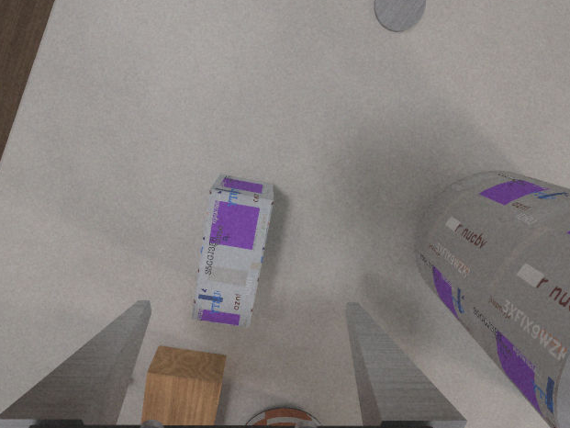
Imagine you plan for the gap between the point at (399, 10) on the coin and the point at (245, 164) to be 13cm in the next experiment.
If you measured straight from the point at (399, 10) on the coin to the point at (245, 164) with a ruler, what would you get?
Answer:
About 9.7cm.
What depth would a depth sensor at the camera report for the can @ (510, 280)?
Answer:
About 12.3cm.
